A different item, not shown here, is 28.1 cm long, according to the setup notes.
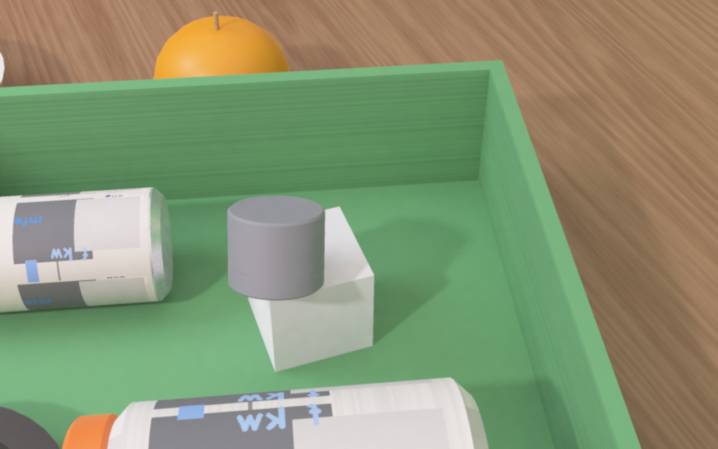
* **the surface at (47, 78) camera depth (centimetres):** 62.6
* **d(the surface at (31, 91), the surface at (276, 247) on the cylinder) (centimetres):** 17.1
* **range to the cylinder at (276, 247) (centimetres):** 39.7
